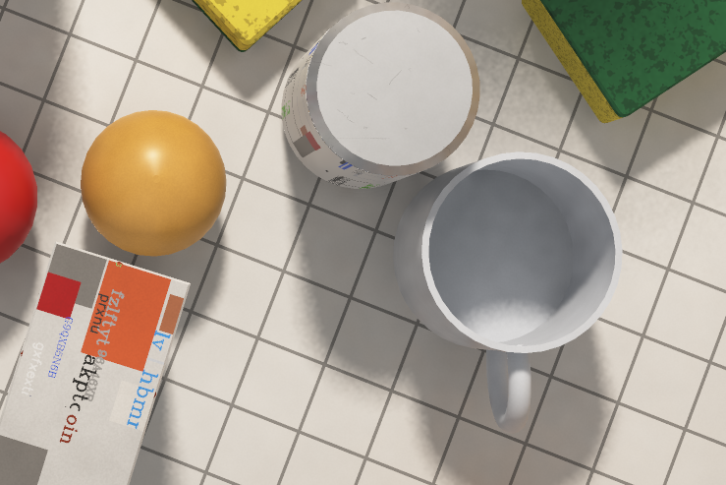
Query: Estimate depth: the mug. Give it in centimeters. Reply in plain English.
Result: Maybe 101 cm.
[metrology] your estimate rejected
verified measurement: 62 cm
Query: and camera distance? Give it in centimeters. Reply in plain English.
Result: According to the information above, 62 cm.
